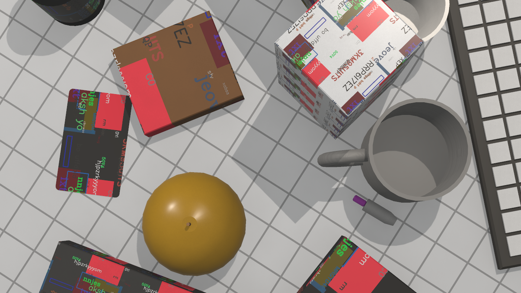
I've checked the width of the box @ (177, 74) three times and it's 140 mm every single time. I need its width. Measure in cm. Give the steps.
Physical size ≈ 14.0 cm (given)
So the width is 14.0 cm.
